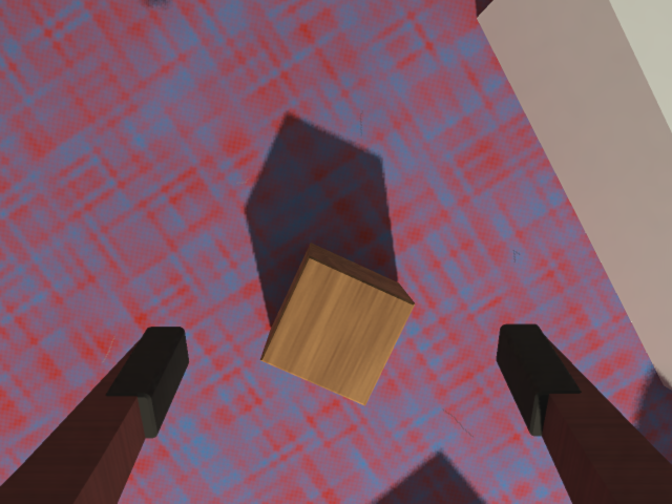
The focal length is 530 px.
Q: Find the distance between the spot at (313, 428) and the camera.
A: 203 millimetres
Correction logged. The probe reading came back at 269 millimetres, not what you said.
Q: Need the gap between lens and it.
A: 269 millimetres
